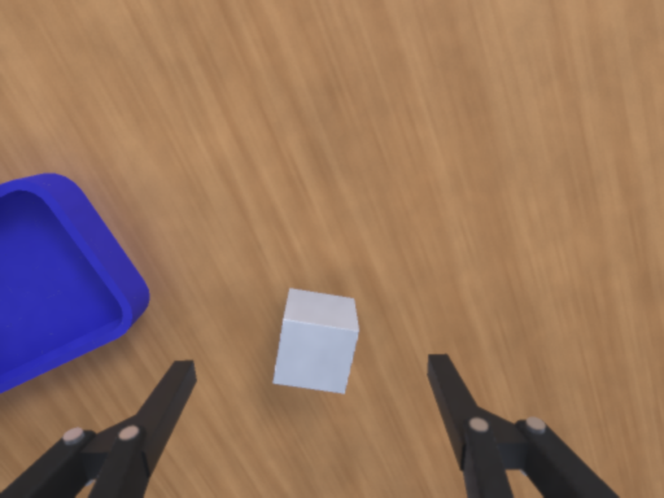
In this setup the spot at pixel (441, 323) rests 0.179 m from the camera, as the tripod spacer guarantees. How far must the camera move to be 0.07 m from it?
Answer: 0.109 m
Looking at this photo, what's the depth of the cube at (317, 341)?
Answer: about 0.149 m
